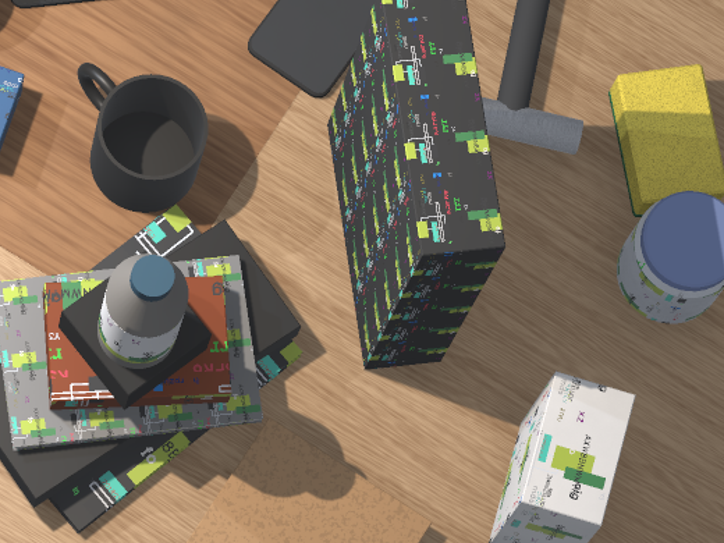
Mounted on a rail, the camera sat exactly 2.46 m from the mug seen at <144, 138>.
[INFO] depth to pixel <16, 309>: 2.38 m
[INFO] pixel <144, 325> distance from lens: 2.25 m
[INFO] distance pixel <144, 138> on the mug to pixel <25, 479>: 0.23 m
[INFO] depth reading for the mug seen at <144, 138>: 2.46 m
